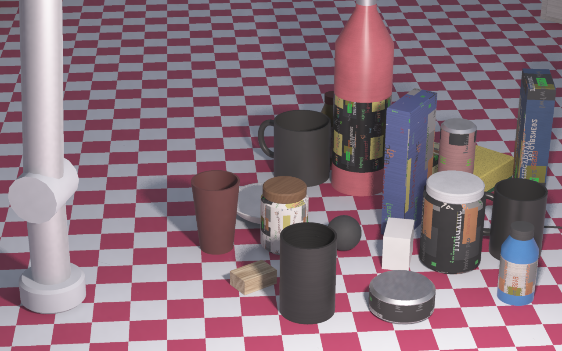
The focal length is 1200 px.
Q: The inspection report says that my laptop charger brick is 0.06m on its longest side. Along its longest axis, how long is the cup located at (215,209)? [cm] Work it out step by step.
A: Distance from the camera ≈ 168.4 cm
Endpoints: (215, 170), (215, 254)
Apparent size = 254 − 170 = 84 px
True size = distance from the camera × apparent size / focal length = 168.4 × 84 / 1200 = 11.8 cm
